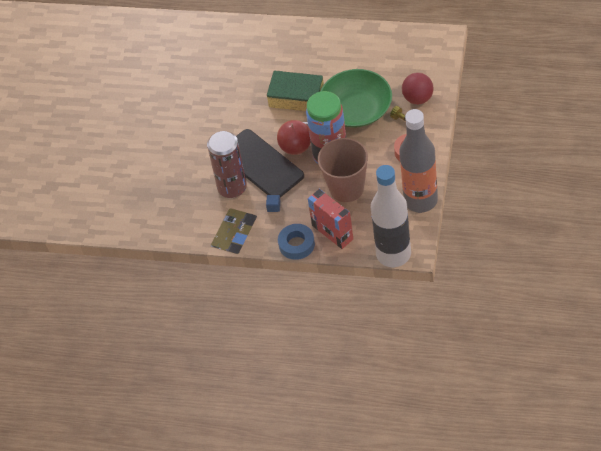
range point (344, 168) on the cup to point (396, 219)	0.25 m
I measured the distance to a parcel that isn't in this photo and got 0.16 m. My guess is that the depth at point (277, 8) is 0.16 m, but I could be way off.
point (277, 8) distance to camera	4.72 m
